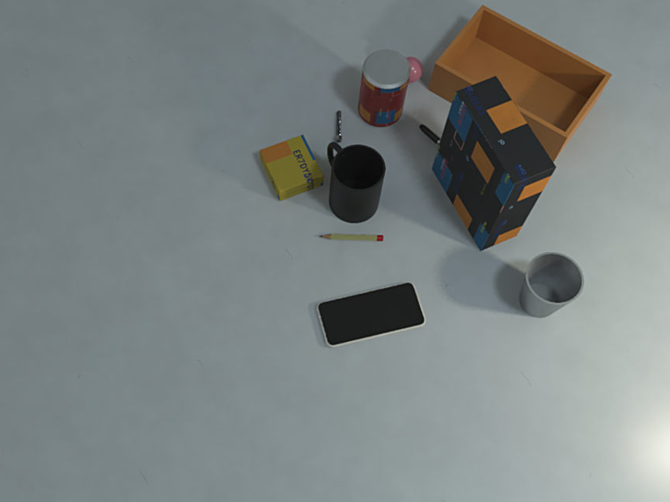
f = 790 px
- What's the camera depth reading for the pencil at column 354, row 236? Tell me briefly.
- It's 1.23 meters away.
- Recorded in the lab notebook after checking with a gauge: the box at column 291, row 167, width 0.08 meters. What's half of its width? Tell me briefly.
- That would be 0.04 meters.
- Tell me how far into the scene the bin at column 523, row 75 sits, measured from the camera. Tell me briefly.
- That's 1.36 meters.
